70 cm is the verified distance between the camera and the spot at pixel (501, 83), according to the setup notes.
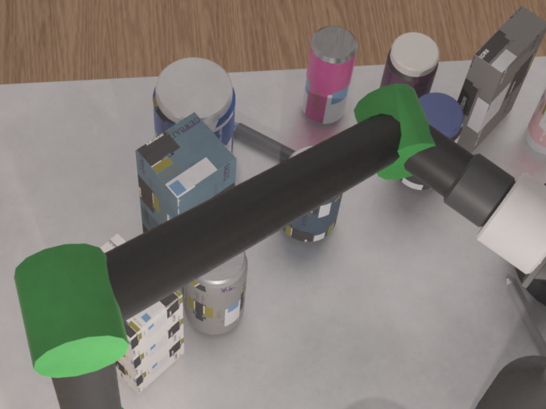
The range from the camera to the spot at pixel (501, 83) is 70 cm.
